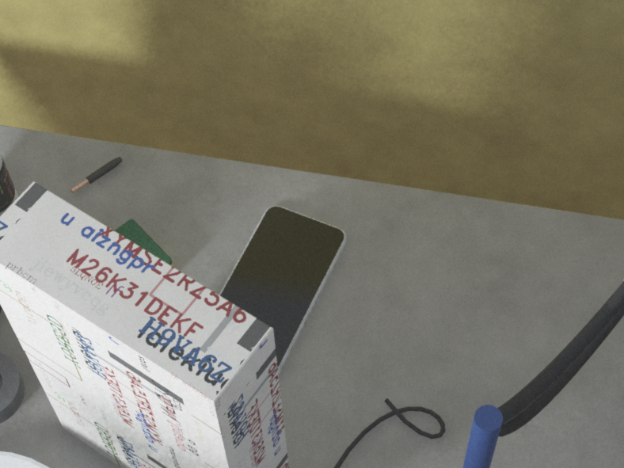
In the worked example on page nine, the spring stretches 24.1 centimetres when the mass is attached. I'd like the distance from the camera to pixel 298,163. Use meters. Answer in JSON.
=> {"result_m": 1.425}
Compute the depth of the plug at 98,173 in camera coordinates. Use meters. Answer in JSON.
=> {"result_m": 1.134}
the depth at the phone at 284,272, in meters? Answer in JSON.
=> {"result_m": 1.074}
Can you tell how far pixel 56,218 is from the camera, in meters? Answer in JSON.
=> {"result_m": 0.777}
